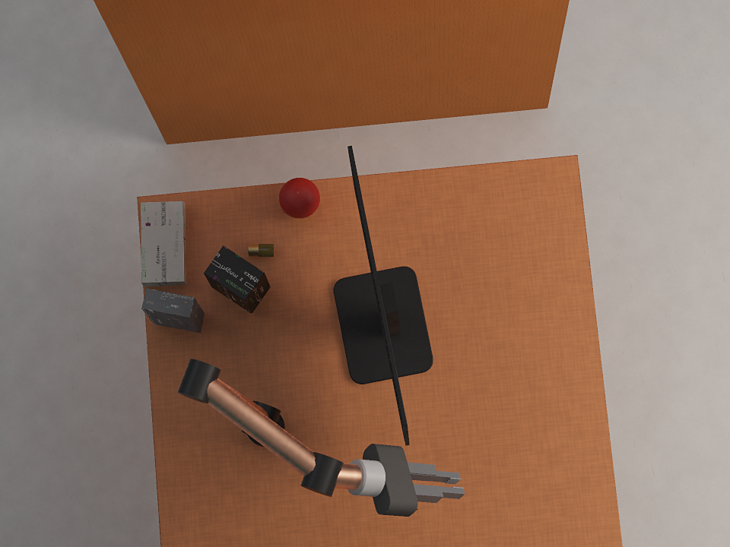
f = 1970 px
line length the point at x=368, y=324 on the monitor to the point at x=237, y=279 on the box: 0.29 meters
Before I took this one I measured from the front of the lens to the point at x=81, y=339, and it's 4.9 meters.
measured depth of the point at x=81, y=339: 4.9 meters
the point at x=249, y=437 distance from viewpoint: 4.08 meters
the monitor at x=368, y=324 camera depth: 4.14 meters
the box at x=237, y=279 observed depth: 4.02 meters
